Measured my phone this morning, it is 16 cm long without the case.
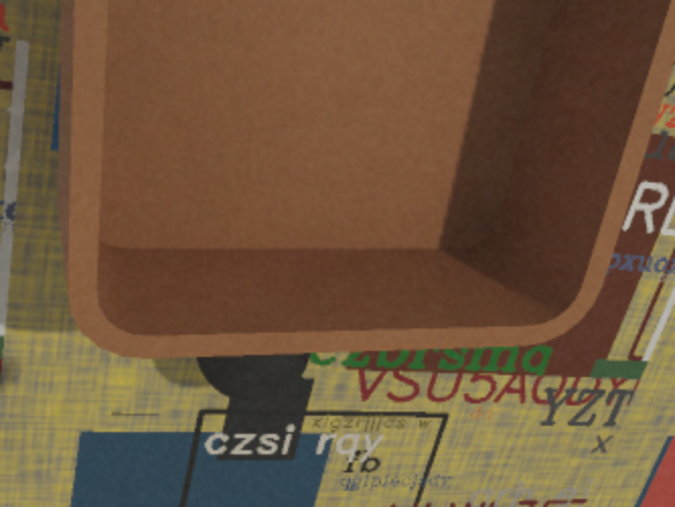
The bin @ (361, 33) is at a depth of 28.5 cm.
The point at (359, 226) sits 31.7 cm from the camera.
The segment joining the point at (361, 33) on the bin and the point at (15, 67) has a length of 10.6 cm.
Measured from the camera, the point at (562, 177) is 29.7 cm away.
